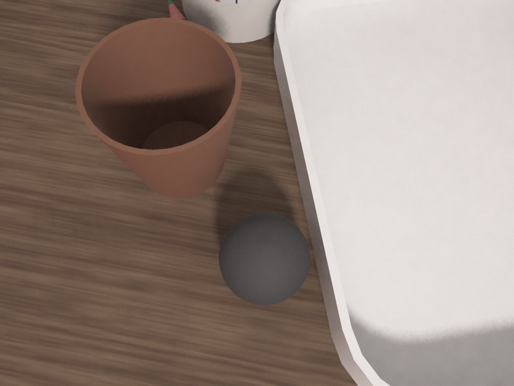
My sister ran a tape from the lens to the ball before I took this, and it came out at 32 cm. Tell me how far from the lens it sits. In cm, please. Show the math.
Depth ≈ 32.0 cm (your figure)
No estimate is needed, so the answer is 32.0 cm.
